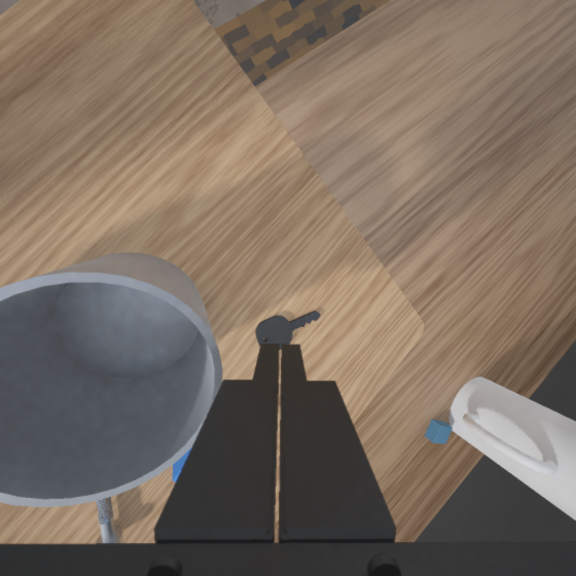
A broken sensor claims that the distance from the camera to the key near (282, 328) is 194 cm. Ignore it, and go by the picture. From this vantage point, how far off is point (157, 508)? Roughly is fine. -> 19 cm.
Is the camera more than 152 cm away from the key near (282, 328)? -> No.
